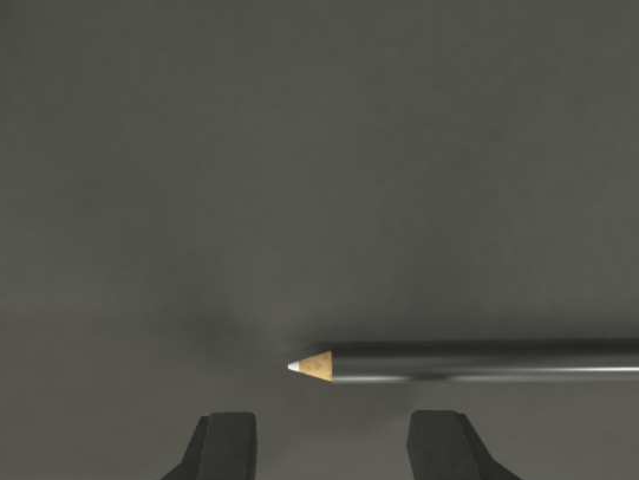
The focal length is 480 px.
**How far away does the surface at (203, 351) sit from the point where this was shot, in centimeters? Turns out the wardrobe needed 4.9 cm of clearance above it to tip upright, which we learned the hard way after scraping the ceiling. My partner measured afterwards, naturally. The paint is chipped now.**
11.2

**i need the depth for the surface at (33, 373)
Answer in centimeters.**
11.4

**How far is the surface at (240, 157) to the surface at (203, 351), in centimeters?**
4.9

